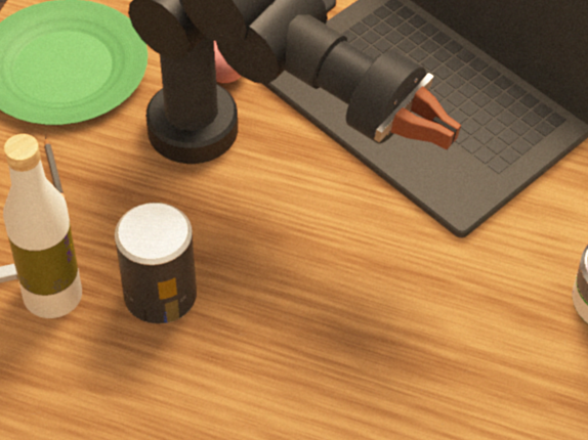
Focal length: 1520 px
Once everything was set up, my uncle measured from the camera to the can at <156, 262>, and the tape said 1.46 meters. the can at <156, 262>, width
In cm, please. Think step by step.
Depth = 146.0 cm (as stated)
Edges: (119, 268), (194, 258)
Size in pixels = sqrt((194 - 119)^2 + (268 - 258)^2) = 76 px
True size = depth * size in pixels / focal length = 146.0 * 76 / 1520 = 7.3 cm
